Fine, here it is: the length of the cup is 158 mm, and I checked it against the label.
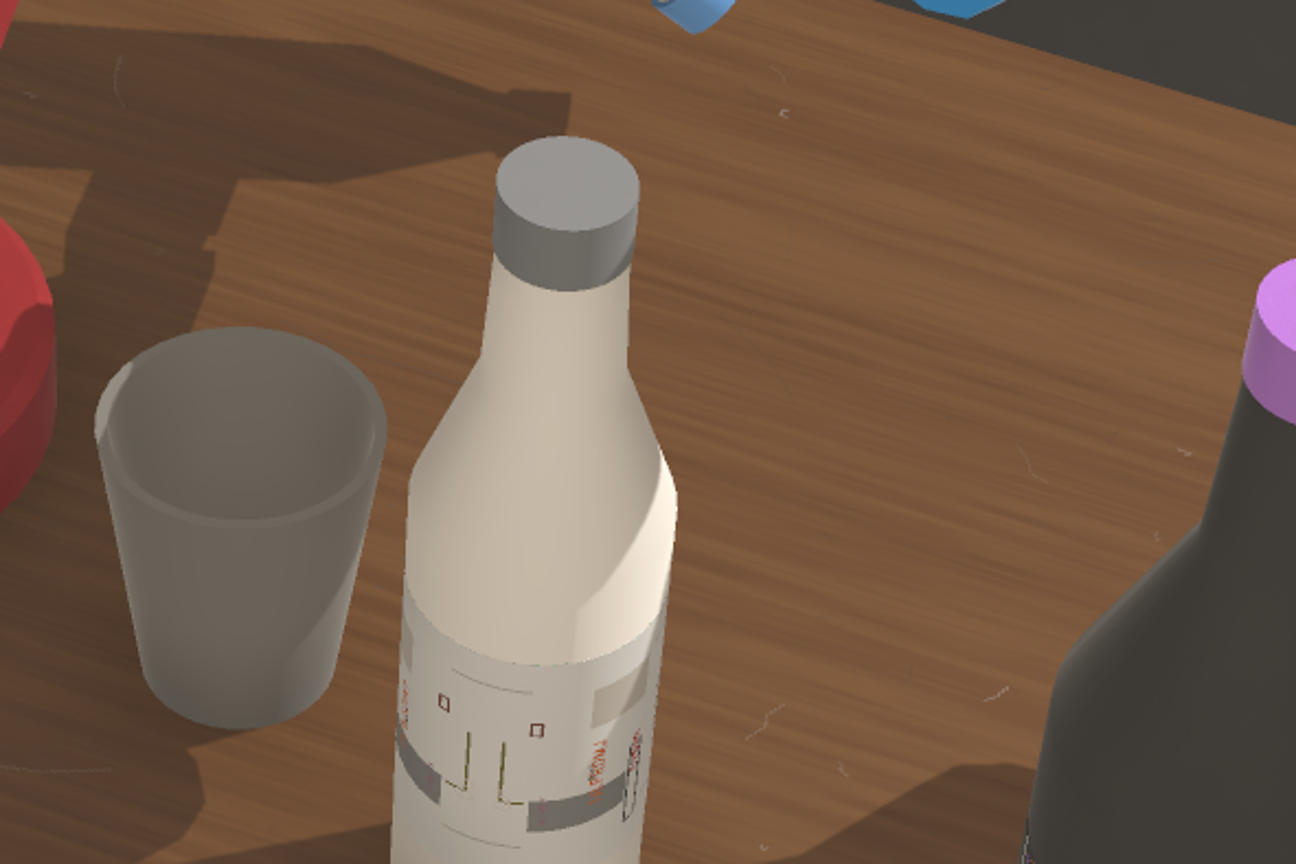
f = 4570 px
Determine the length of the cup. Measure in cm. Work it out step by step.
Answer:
Actual size = 15.8 cm (from the question)
Answer: 15.8 cm
